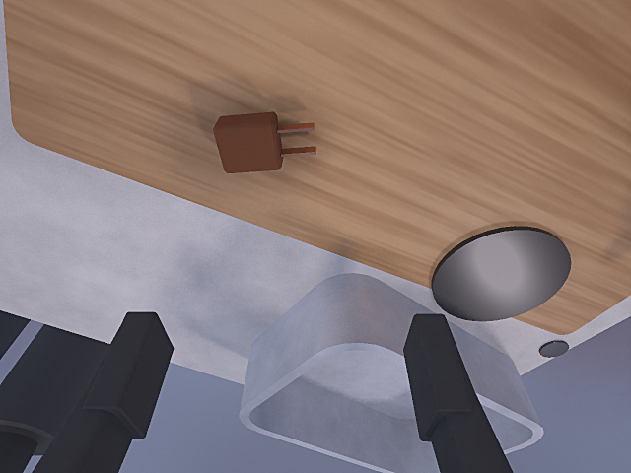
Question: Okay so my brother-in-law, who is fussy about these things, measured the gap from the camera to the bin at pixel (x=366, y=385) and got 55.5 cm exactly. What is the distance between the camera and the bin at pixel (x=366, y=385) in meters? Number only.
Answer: 0.555

